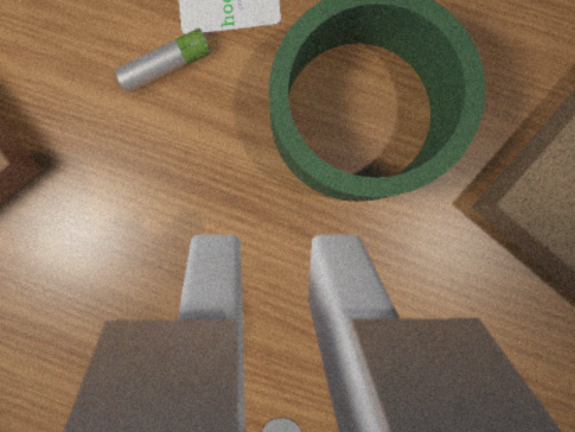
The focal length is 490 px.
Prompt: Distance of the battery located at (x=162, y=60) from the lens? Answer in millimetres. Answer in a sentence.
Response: In camera coordinates, the battery located at (x=162, y=60) has a depth of 246mm.

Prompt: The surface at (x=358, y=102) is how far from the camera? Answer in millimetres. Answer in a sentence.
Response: The surface at (x=358, y=102) is at a depth of 262mm.

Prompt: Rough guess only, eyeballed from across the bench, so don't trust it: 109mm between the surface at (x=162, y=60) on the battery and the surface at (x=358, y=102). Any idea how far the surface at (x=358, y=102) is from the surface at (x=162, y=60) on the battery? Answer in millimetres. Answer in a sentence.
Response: The 3D distance between the surface at (x=162, y=60) on the battery and the surface at (x=358, y=102) comes to 105mm.

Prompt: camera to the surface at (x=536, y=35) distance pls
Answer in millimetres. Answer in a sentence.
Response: Seen from the camera, the surface at (x=536, y=35) lies at a depth of 265mm.

